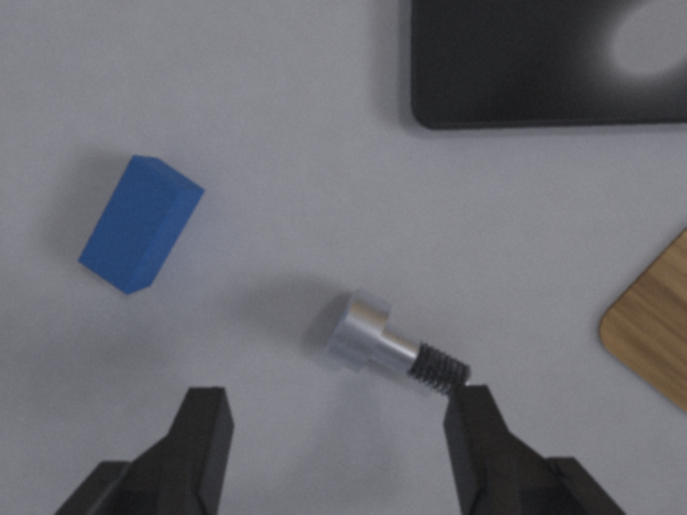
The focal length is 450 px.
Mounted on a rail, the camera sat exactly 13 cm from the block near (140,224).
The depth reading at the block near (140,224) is 13 cm.
